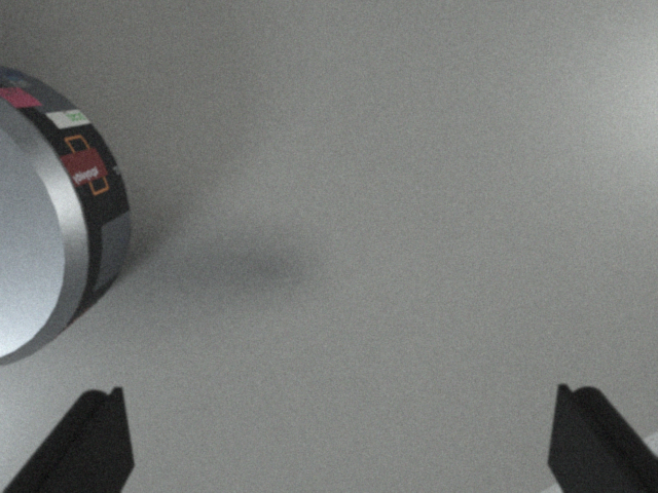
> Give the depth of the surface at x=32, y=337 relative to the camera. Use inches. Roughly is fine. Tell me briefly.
Maybe 6 inches.
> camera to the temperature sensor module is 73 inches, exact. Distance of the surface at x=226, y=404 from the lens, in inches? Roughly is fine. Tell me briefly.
About 7 inches from the camera.
